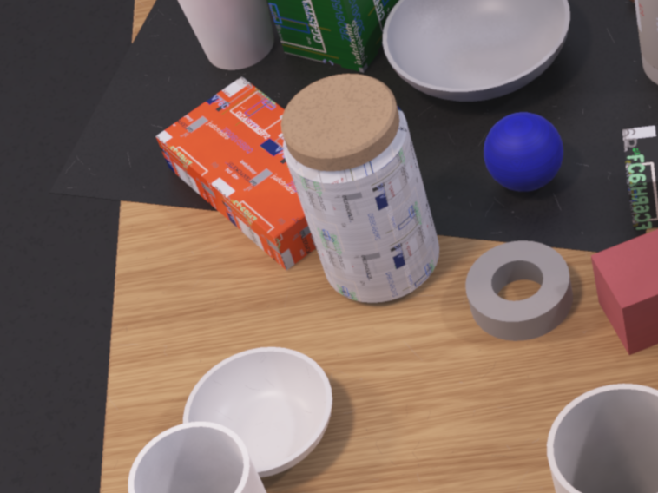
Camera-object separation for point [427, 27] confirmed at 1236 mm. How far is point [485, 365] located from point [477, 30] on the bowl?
295 mm
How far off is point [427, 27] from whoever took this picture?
1236 mm
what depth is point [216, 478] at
976 mm
